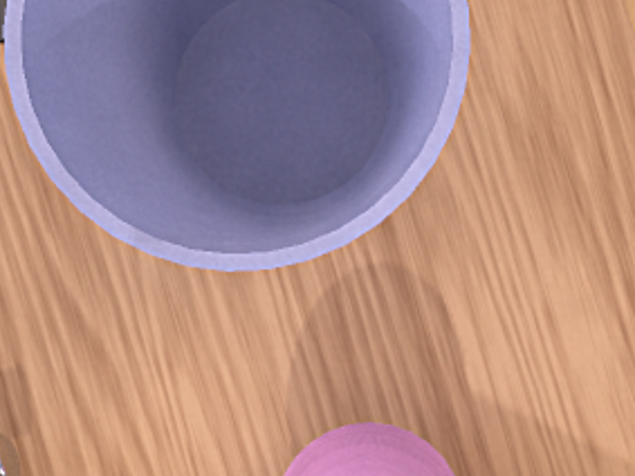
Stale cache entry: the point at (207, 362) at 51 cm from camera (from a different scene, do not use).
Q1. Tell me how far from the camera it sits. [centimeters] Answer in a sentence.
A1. The point at (207, 362) sits 27.3 cm from the camera.

